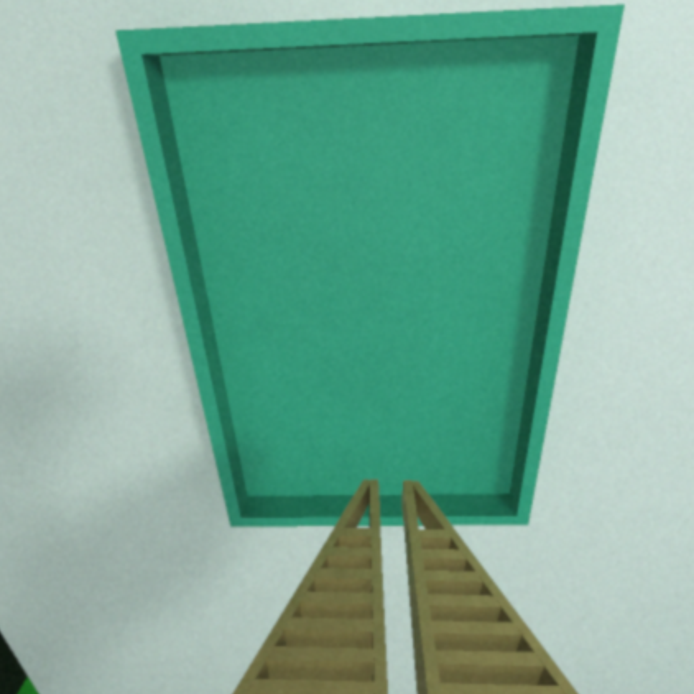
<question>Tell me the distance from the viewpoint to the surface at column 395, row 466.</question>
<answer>about 27.7 cm</answer>
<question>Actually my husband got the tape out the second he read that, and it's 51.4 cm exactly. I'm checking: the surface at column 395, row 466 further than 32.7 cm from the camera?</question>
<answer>yes</answer>
